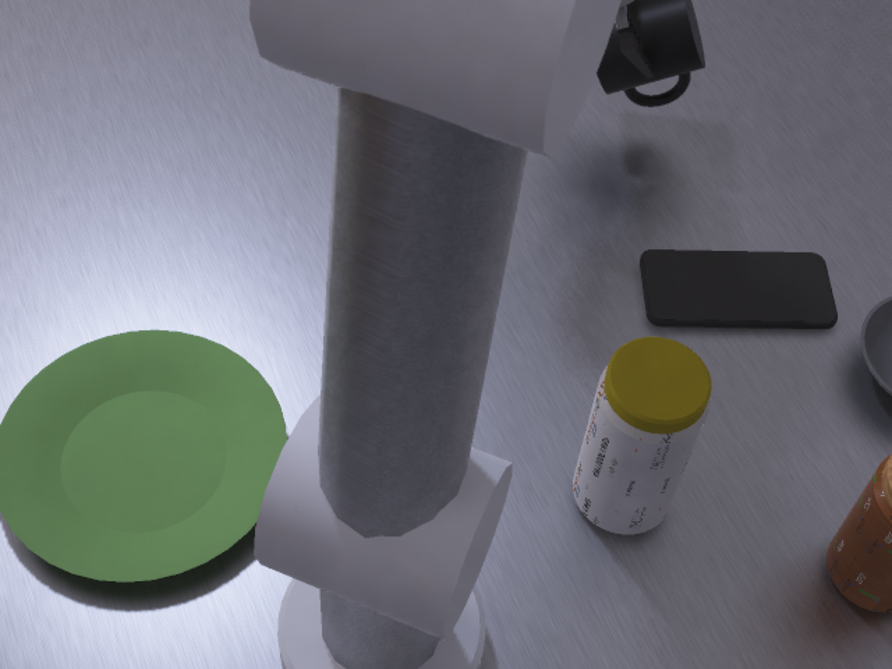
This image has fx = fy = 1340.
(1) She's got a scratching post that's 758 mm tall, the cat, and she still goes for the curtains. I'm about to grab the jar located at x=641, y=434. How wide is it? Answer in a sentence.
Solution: The physical width of the jar located at x=641, y=434 comes out to 68 mm.
